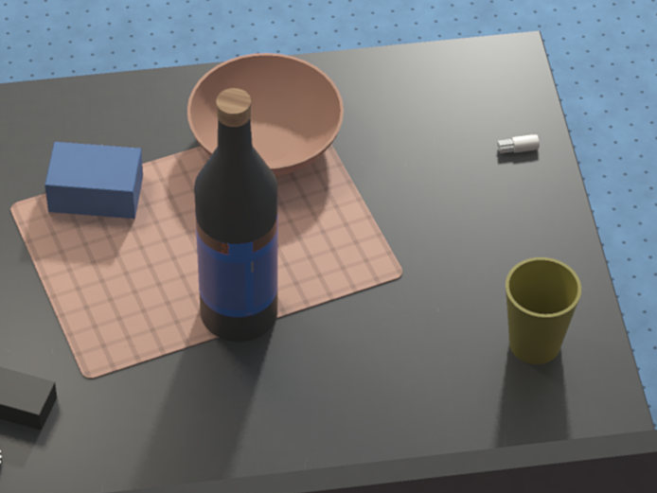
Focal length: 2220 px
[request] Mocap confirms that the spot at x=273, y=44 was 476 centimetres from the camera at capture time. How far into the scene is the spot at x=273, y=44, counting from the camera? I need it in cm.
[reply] That's given as 476 centimetres.
